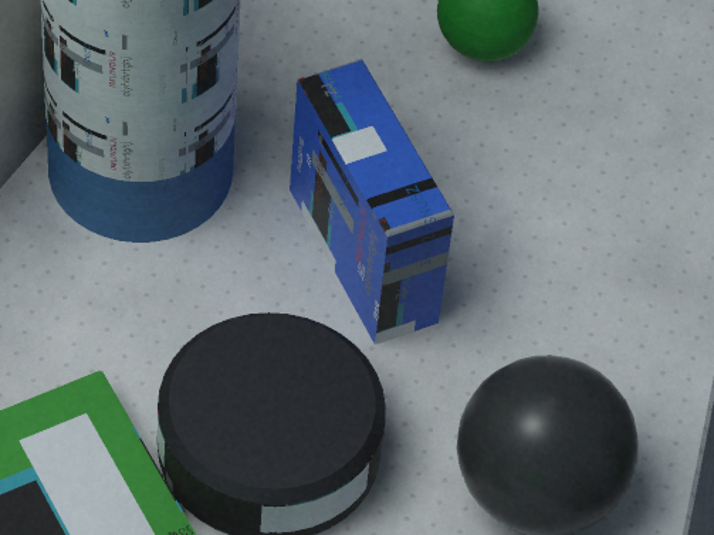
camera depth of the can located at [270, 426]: 102 cm
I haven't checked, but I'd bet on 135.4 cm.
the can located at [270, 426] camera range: 102 cm
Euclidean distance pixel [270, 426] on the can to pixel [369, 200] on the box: 9.3 cm
